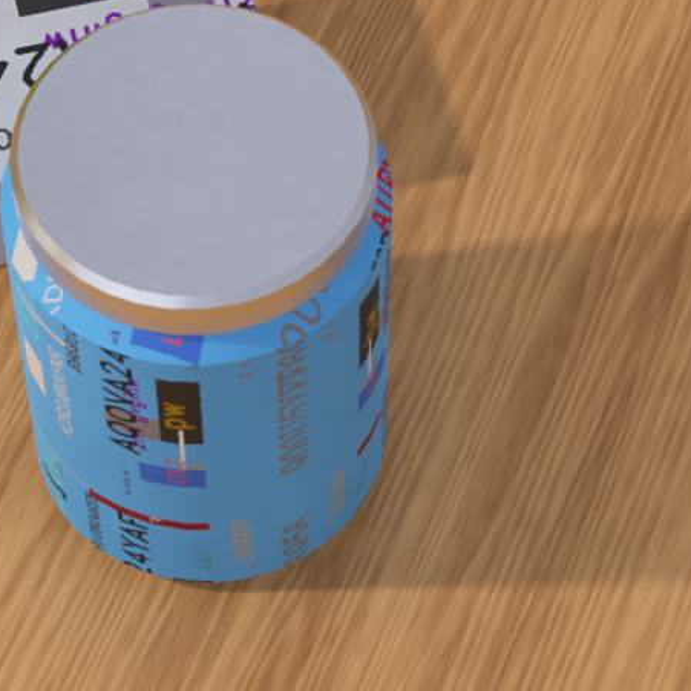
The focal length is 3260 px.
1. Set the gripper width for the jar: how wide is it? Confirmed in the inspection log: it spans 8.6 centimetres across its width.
8.6 centimetres
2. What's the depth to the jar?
approx. 70.2 centimetres
